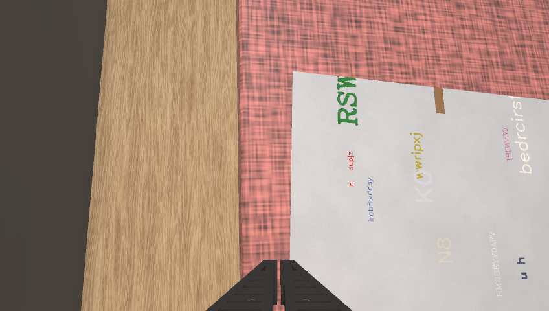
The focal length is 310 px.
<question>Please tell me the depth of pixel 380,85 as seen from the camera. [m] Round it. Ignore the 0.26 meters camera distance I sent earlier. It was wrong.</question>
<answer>0.21</answer>
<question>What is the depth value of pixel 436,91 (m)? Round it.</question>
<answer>0.21</answer>
